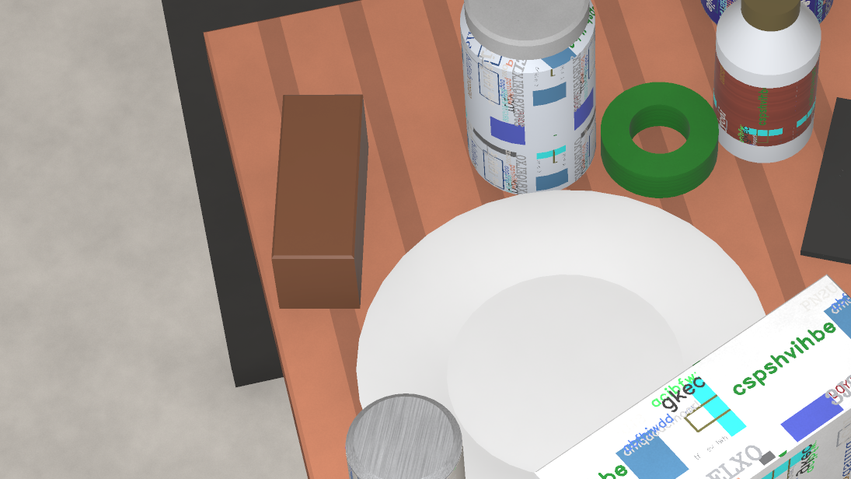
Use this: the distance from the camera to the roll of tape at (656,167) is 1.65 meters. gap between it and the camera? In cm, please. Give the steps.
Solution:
Depth = 165.0 cm (given)
There's nothing to calculate: the depth is 165.0 cm.
